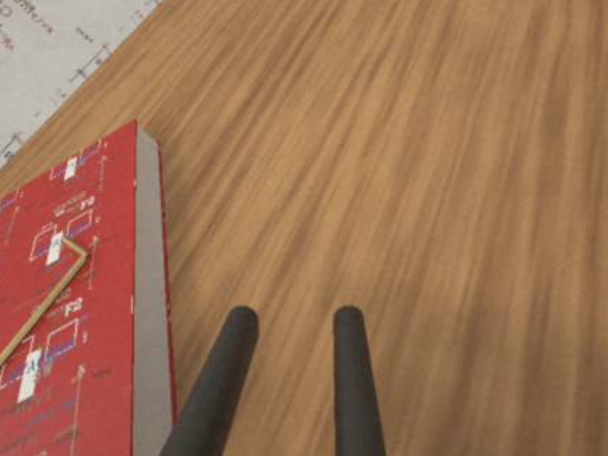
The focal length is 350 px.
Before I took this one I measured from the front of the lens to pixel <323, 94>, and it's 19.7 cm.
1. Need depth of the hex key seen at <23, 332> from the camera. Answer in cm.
16 cm
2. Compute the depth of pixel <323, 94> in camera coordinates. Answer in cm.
19.7 cm
